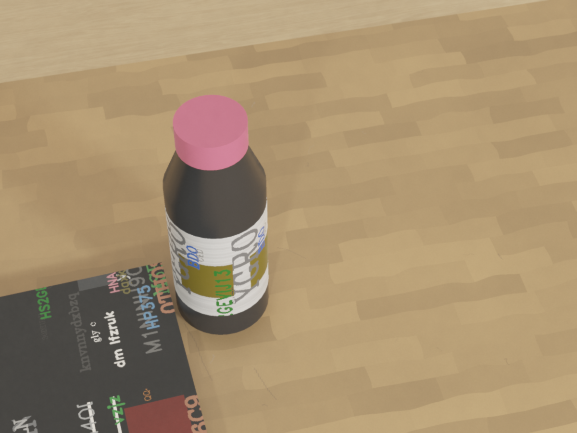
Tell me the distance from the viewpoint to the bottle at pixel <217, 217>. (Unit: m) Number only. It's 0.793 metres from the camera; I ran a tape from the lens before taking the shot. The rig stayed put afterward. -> 0.793
